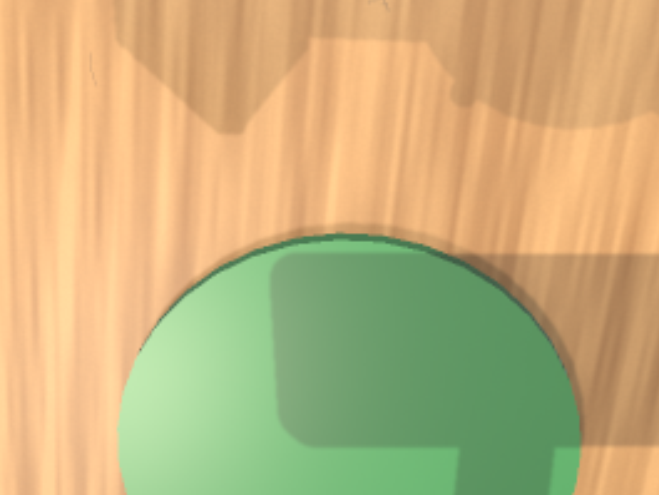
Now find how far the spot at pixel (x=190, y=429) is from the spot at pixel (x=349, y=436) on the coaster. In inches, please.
1.3

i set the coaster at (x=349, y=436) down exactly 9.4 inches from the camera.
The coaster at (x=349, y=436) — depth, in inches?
9.4

